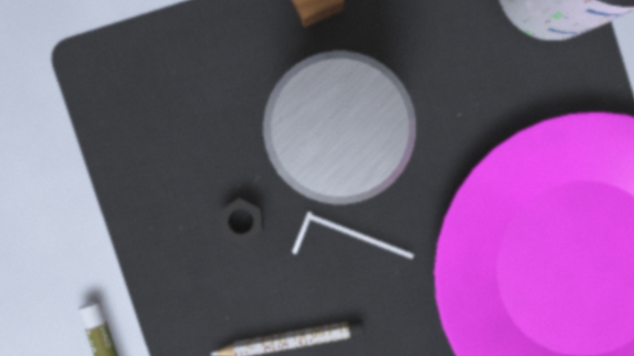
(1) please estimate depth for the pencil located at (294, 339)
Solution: 41 centimetres
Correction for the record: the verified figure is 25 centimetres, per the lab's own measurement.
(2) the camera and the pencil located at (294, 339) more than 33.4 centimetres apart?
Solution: No
